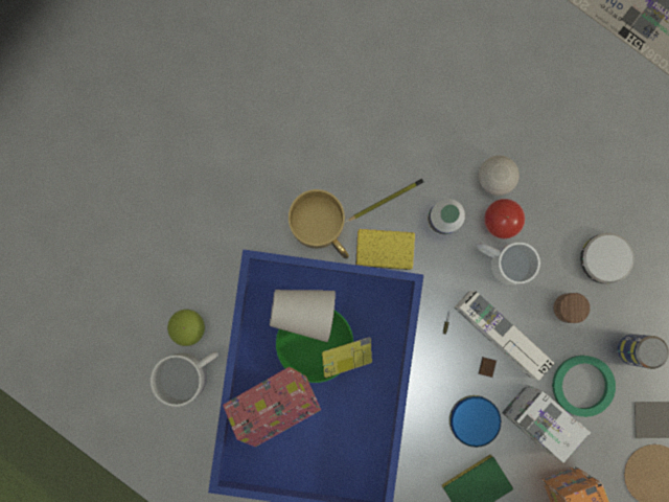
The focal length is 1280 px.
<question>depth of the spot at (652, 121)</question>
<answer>About 2.18 meters.</answer>
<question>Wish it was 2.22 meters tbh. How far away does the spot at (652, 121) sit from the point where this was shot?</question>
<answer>2.18 meters.</answer>
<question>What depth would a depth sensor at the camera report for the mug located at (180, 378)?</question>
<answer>Its depth is about 2.15 meters.</answer>
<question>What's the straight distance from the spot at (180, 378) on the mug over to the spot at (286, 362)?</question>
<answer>Roughly 0.18 meters in a straight line.</answer>
